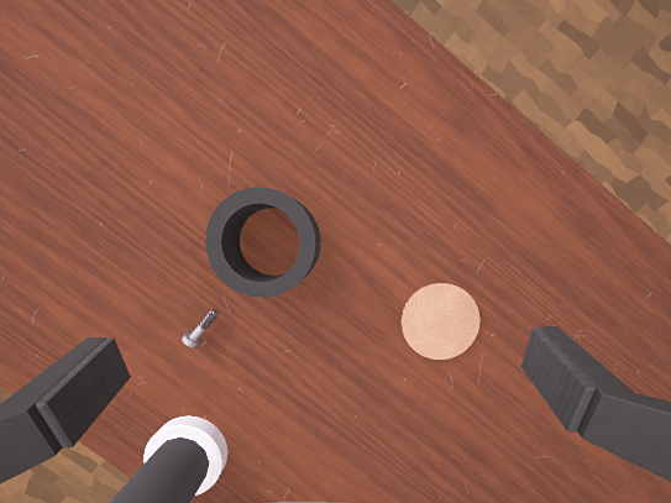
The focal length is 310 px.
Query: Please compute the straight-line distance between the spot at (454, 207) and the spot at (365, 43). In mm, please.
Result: around 197 millimetres
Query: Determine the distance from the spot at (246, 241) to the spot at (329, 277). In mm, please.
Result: around 101 millimetres
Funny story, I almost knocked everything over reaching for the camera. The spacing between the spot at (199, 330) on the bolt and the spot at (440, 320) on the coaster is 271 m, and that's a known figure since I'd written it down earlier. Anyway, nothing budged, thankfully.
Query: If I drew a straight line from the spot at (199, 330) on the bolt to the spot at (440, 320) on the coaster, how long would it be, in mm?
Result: It looks closer to 271 millimetres, so I'd double-check that 271 m.
